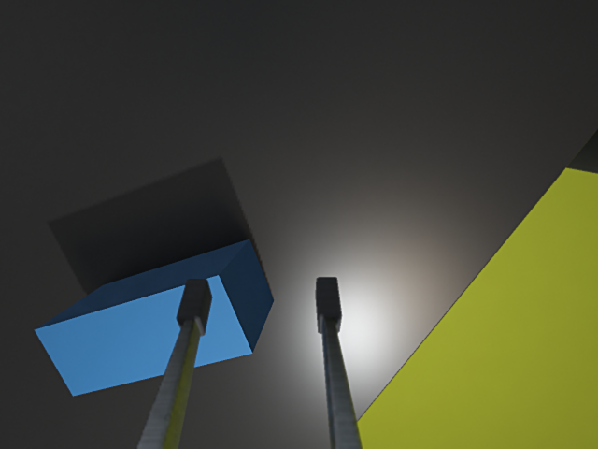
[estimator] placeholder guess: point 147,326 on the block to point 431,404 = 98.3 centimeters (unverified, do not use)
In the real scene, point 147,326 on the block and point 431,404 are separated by 135.7 centimeters, point to point.
